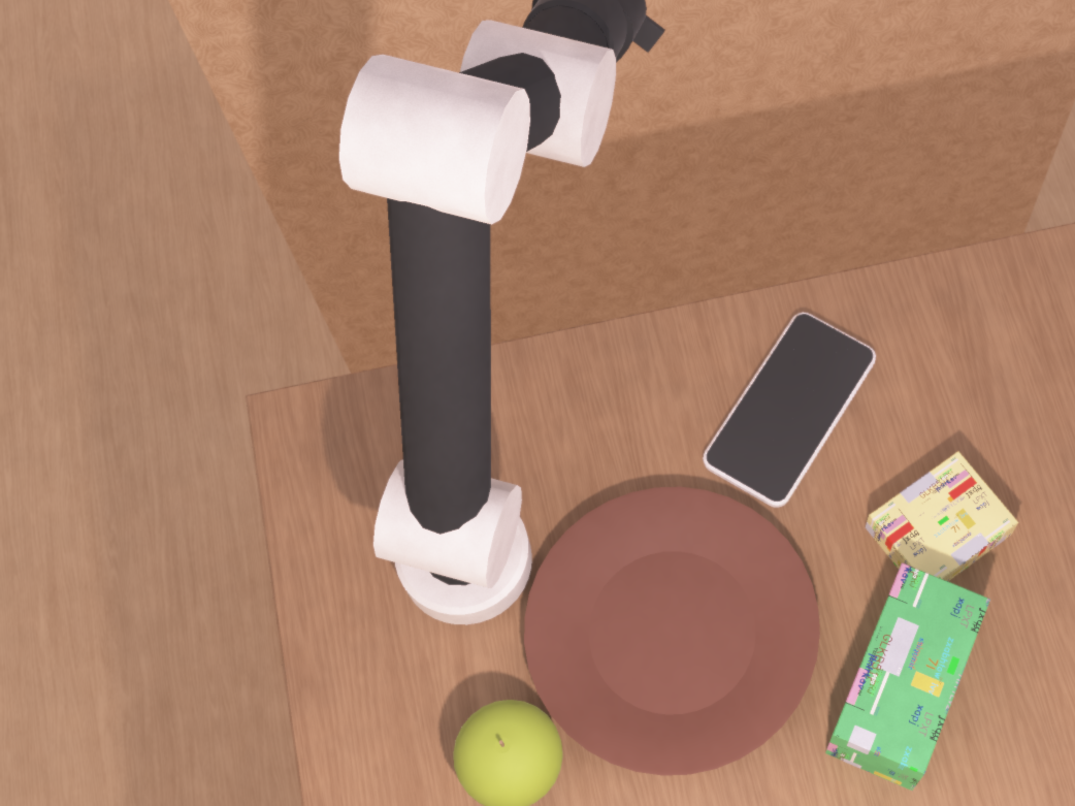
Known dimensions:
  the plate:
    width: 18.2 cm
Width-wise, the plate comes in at 18.2 cm.
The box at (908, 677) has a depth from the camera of 95.3 cm.
